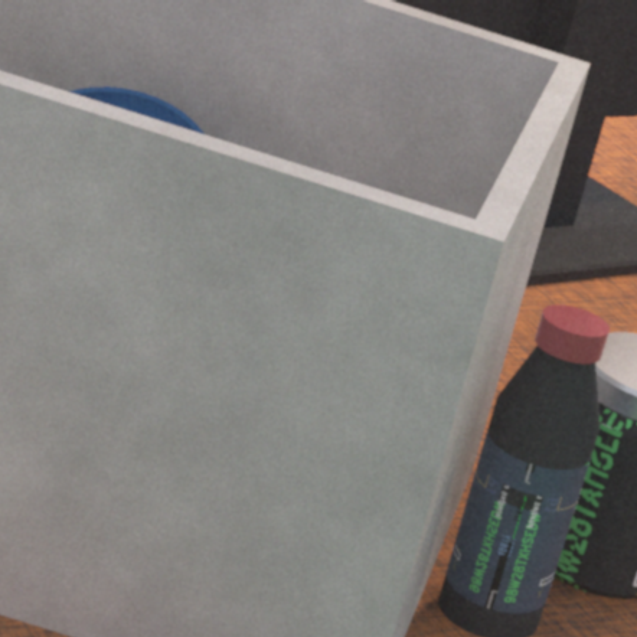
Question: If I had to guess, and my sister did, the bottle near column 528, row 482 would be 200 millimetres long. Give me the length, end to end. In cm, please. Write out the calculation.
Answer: Depth ≈ 104.2 cm
Endpoints: (481, 636), (579, 309)
Size in pixels = √((579 − 481)² + (636 − 309)²) = 341 px
Focal length ≈ 2380 px
True size = depth × size in pixels ÷ focal length = 104.2 × 341 ÷ 2380 = 14.9 cm
